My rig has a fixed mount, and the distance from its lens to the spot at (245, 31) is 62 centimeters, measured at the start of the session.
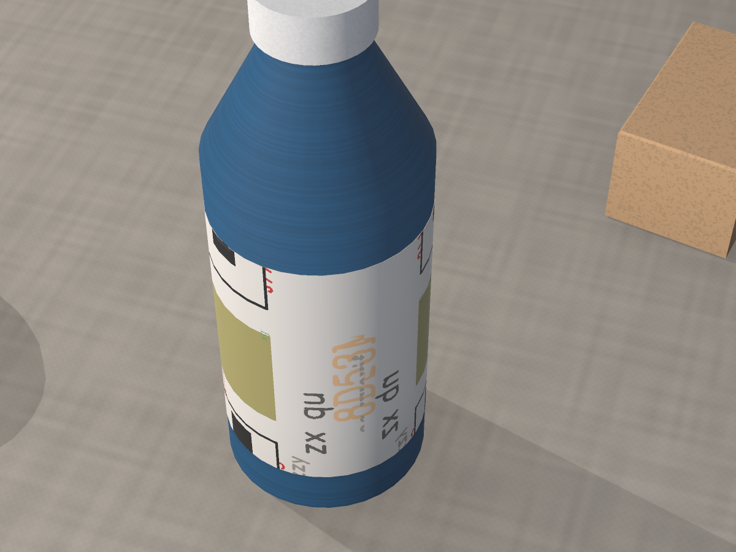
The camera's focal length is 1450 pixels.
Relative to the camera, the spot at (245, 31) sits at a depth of 62 centimeters.
